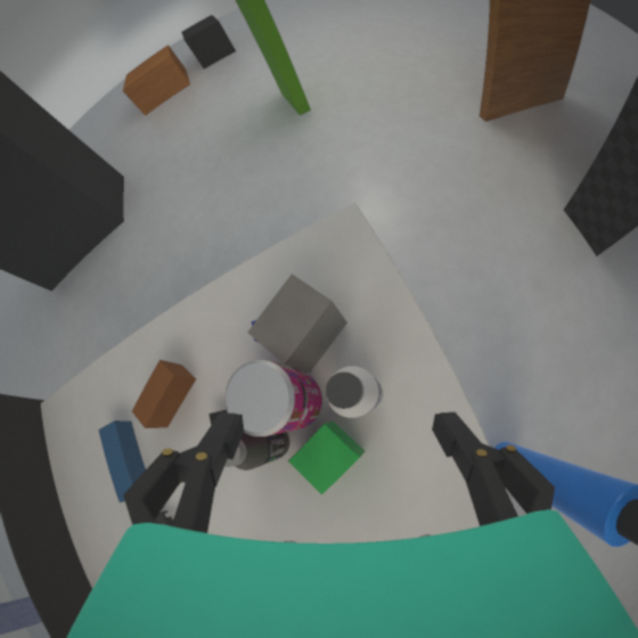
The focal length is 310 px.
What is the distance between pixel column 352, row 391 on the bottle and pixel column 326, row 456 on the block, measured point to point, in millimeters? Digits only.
115

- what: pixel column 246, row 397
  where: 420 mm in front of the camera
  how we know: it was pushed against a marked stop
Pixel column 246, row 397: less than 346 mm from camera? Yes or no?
No.

